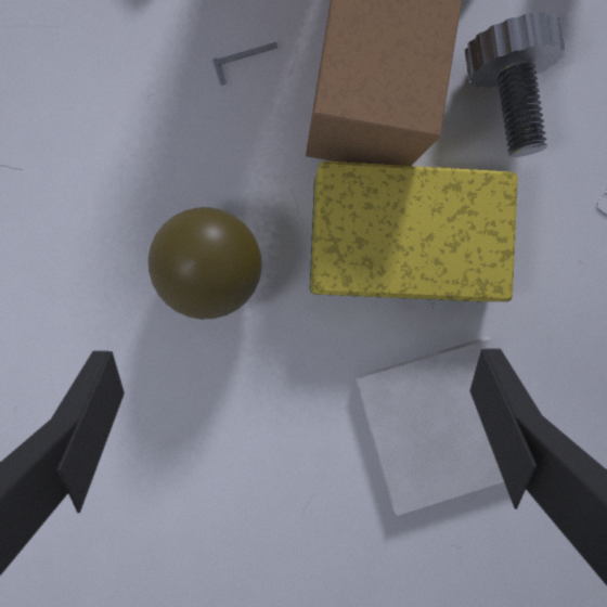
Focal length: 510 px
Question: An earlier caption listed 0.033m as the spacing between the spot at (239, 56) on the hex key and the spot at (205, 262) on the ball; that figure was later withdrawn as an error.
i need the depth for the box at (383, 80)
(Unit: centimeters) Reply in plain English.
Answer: Its depth is about 22.3 cm.

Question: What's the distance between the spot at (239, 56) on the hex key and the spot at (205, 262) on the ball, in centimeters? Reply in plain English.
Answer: Approximately 13.1 cm.

